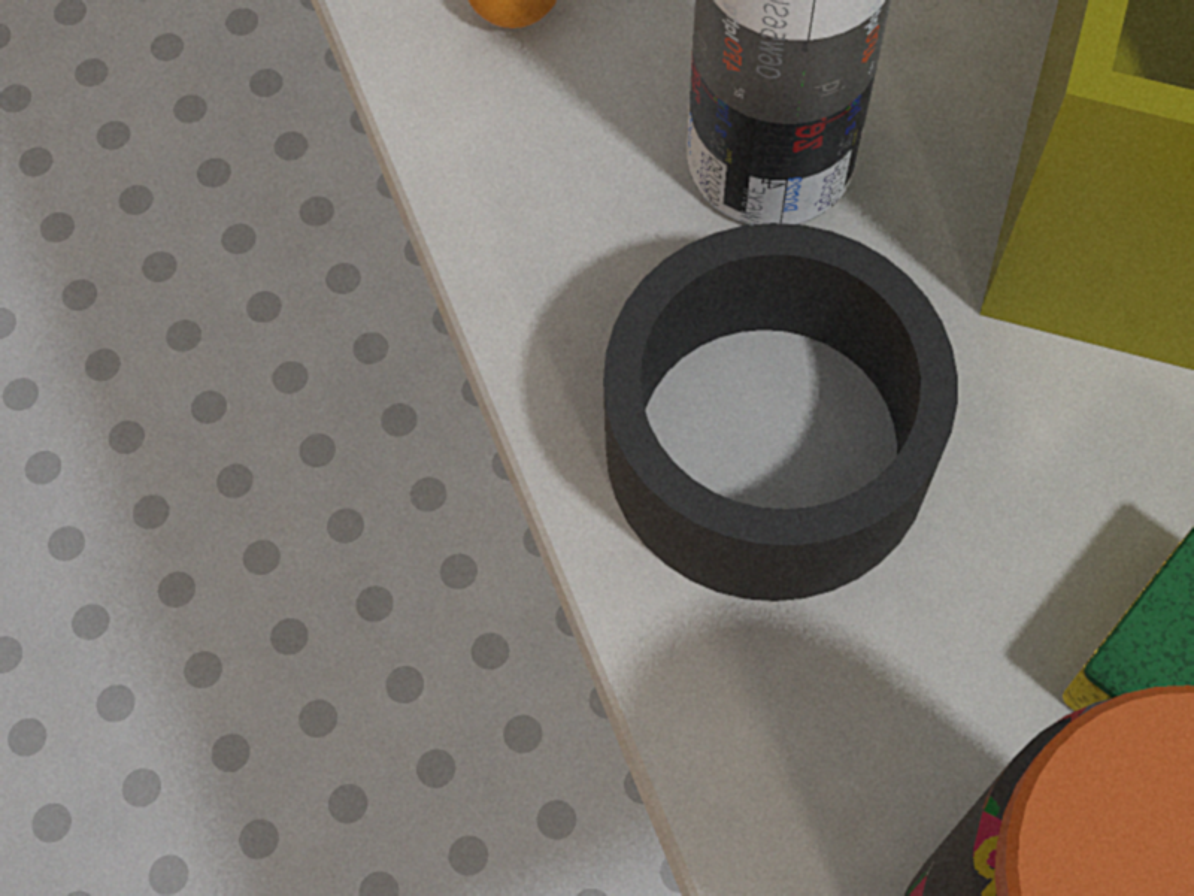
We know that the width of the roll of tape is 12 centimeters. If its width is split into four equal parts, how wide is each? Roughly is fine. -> 3 centimeters
